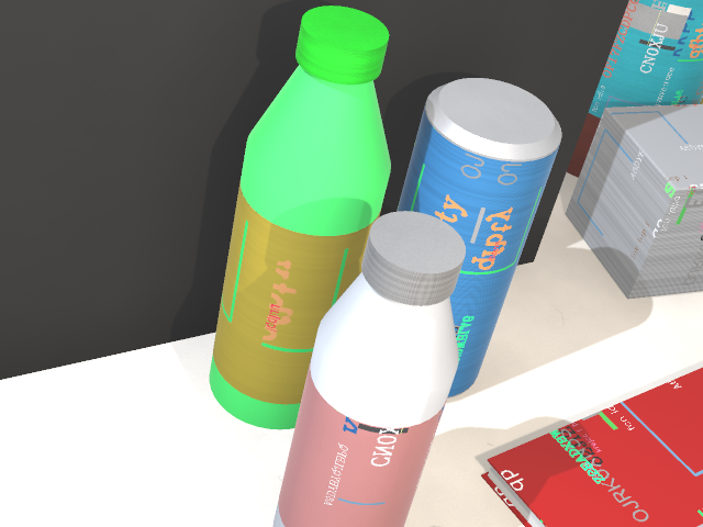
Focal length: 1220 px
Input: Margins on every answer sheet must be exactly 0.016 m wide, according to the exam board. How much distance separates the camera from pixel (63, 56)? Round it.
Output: 0.41 m
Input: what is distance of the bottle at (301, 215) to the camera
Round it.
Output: 0.43 m
